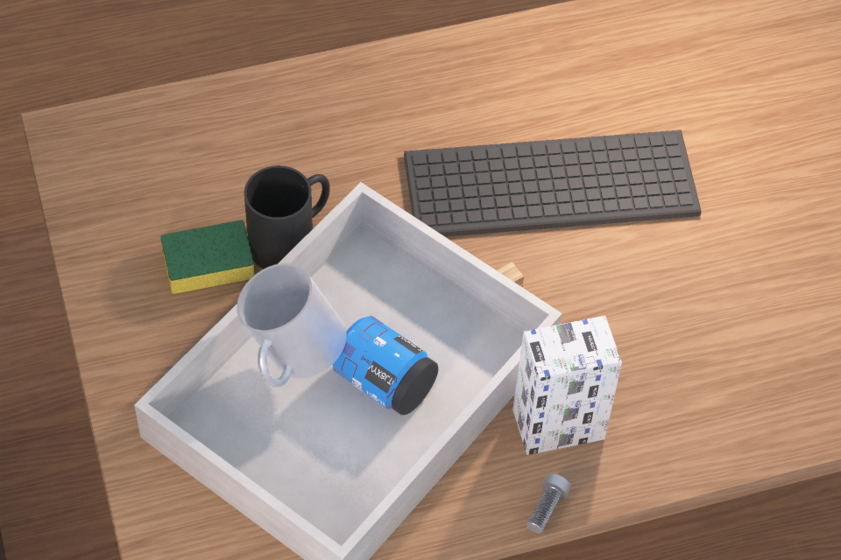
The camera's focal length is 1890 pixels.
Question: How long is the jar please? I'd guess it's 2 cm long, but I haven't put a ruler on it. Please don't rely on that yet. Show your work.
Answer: Distance ≈ 216.5 cm
Edge pixels: (346, 339), (427, 394)
Apparent span = √((427 - 346)² + (394 - 339)²) = 98 px
Real span = distance · apparent span / focal length = 216.5 · 98 / 1890 = 11.2 cm
